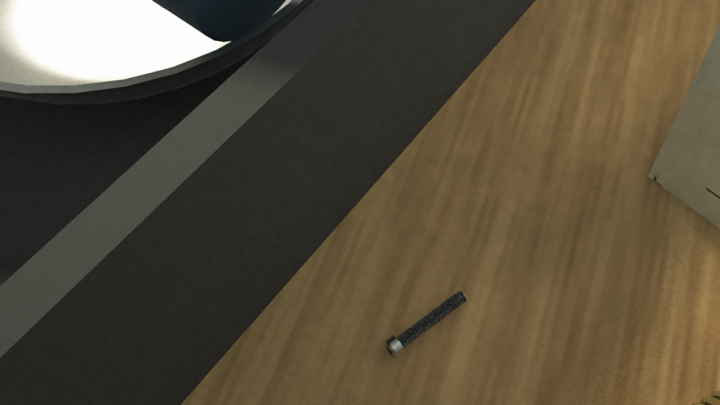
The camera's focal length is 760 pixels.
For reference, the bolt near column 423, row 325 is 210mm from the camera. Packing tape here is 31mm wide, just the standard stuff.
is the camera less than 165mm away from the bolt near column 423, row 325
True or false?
False.
